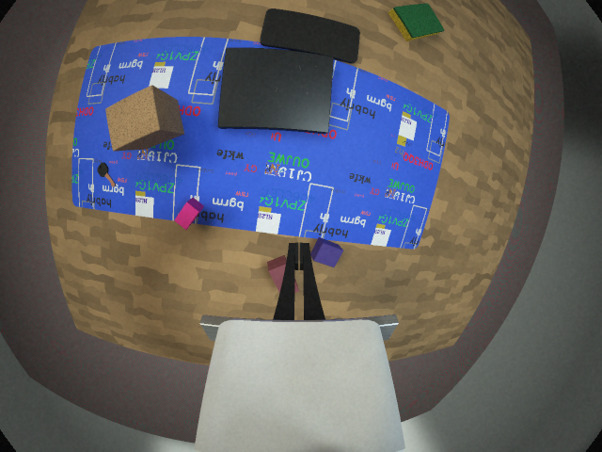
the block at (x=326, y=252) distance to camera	34.2 cm
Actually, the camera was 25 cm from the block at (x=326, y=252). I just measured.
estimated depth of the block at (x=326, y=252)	25 cm
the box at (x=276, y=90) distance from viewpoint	18.6 cm
